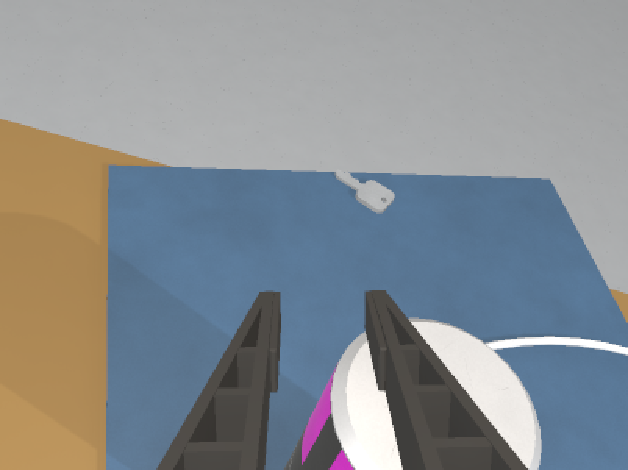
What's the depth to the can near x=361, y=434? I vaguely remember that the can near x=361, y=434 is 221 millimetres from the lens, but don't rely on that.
About 219 millimetres.
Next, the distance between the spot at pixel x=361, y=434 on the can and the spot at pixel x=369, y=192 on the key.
About 243 millimetres.
